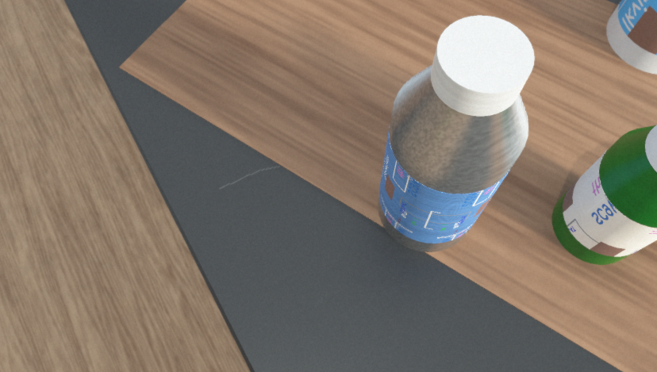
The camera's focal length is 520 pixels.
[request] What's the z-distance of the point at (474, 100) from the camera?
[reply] 159 millimetres
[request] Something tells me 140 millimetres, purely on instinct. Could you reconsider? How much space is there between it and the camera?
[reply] 159 millimetres
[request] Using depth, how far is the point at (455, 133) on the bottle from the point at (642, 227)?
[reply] 102 millimetres
